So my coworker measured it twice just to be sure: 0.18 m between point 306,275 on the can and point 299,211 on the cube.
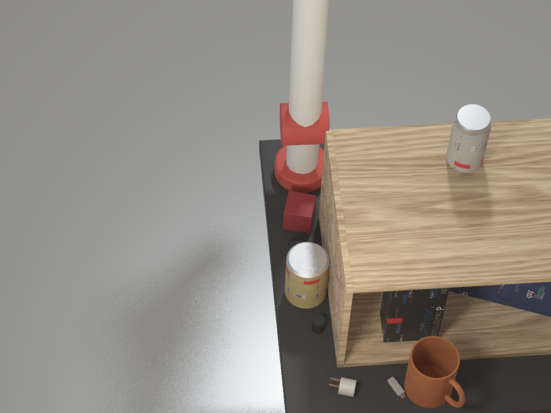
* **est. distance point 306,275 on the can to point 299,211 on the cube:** 0.18 m
